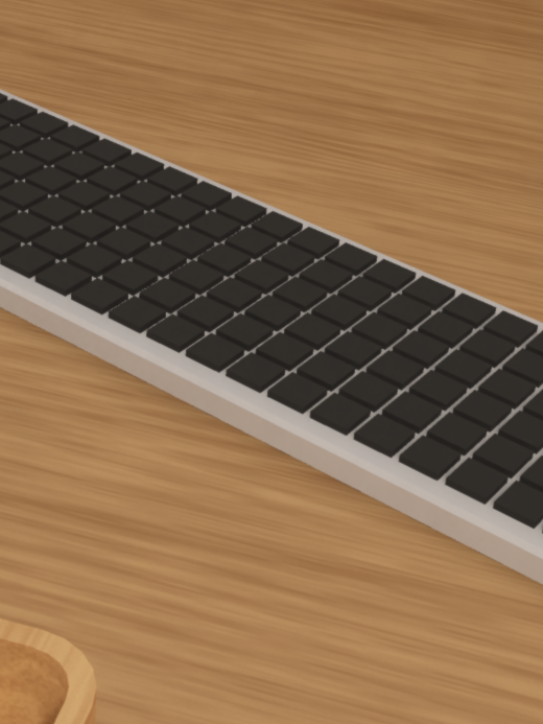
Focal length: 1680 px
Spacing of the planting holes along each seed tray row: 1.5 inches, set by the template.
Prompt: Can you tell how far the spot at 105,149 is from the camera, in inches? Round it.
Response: 30

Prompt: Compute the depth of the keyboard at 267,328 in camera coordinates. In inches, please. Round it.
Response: 26

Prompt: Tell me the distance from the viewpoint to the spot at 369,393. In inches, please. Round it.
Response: 24

